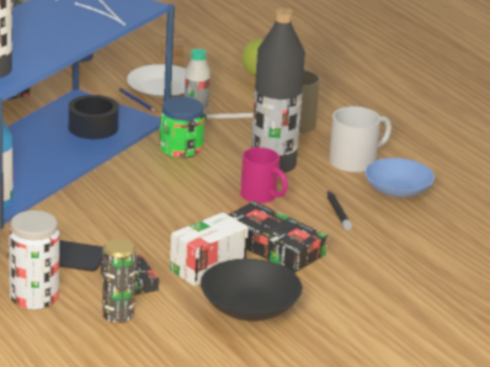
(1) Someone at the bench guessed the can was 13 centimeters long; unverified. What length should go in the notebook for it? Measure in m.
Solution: 0.14 m
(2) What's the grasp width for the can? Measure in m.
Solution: 0.05 m
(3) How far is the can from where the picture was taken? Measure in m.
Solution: 2.89 m
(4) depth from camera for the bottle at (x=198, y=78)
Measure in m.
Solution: 3.54 m
